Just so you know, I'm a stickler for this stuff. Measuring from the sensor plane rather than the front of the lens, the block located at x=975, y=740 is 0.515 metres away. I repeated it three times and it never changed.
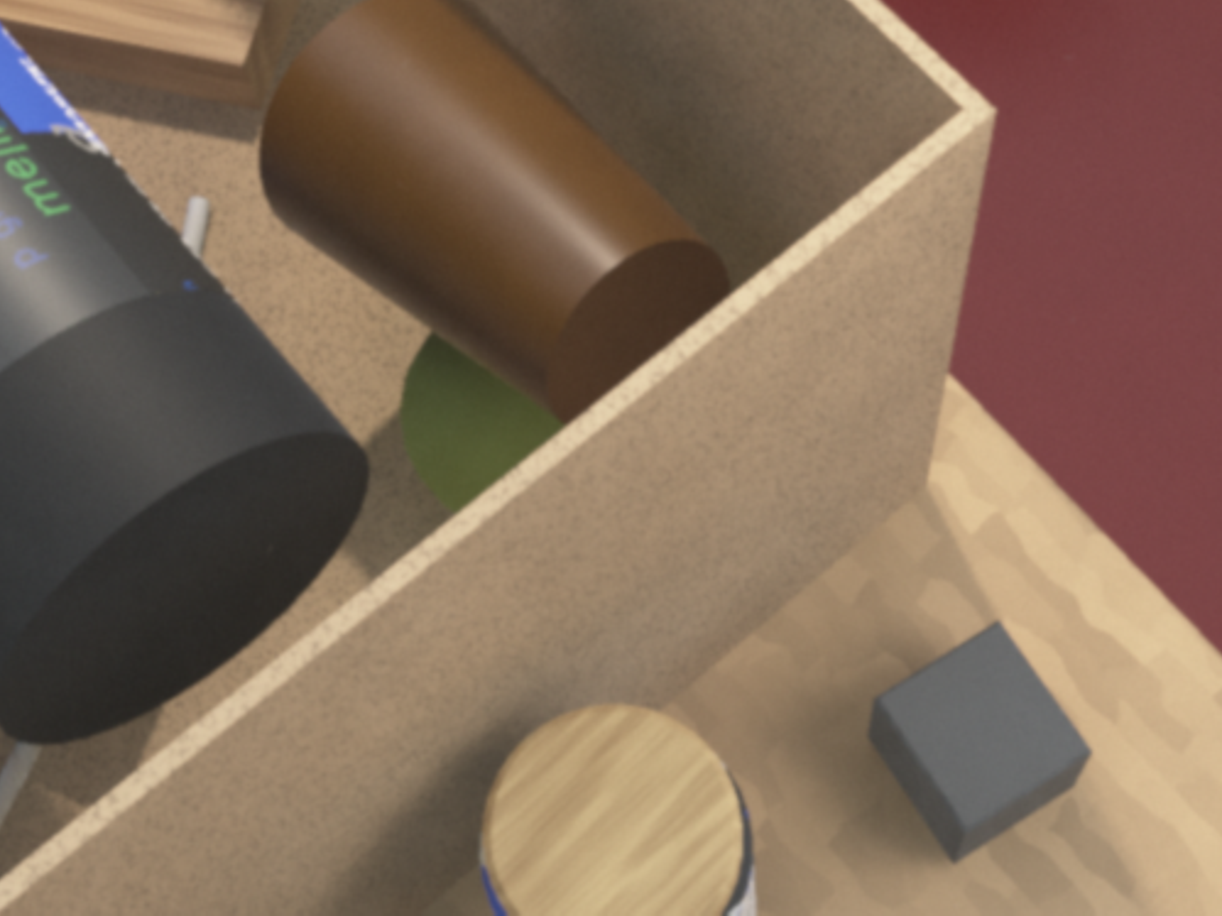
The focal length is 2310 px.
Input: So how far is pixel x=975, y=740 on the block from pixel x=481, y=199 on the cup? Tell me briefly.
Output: From pixel x=975, y=740 on the block to pixel x=481, y=199 on the cup it is 0.164 metres.
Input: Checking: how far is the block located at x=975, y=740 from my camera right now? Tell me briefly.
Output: The block located at x=975, y=740 is at a depth of 0.515 metres.
